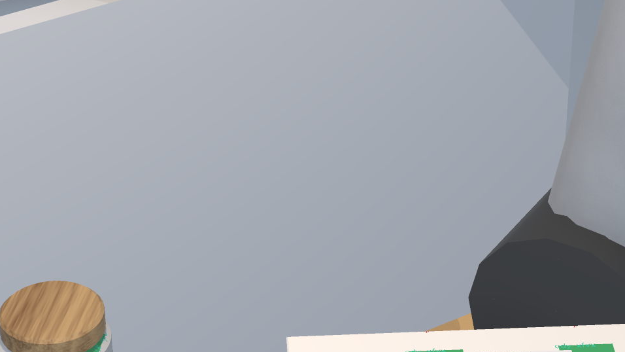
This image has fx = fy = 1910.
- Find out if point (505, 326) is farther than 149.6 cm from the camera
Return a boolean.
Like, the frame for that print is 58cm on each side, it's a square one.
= false
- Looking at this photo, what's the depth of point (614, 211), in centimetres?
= 96.9
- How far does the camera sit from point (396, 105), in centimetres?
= 127.7
